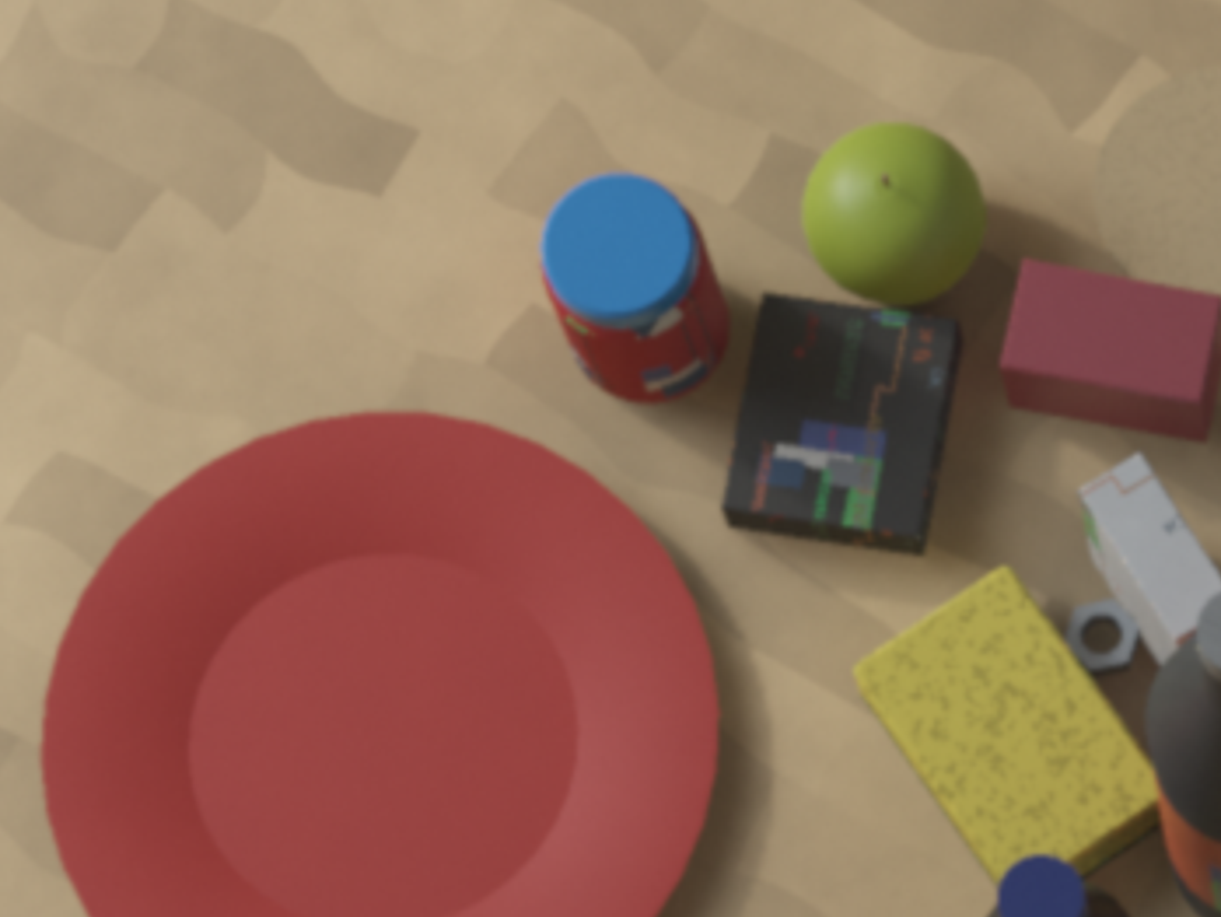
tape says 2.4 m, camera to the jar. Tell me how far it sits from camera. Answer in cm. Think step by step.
Distance ≈ 240.0 cm (from the question)
So the depth is 240.0 cm.
